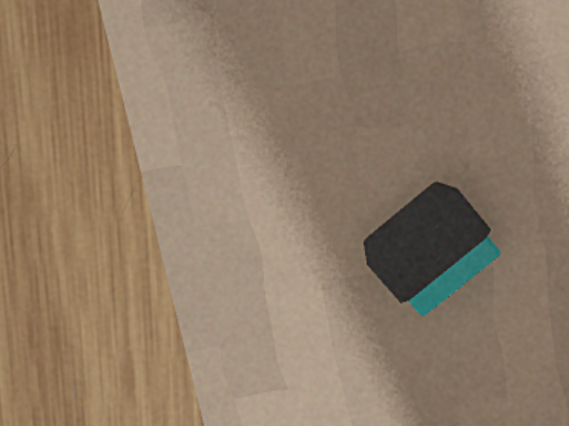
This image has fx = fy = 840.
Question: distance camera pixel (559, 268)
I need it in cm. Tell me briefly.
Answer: Roughly 27.5 cm from the viewpoint.

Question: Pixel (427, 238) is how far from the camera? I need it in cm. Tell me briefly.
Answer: Its depth is about 26.6 cm.

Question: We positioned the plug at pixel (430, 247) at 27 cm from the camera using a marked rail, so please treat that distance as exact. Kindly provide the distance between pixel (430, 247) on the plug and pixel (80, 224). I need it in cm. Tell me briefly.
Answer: 11.4 cm

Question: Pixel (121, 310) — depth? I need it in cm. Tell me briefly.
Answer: Depth: 28.9 cm.

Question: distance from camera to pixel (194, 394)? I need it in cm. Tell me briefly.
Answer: The camera is 29.5 cm from pixel (194, 394).

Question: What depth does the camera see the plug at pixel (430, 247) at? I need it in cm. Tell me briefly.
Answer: The camera is 27 cm from the plug at pixel (430, 247).

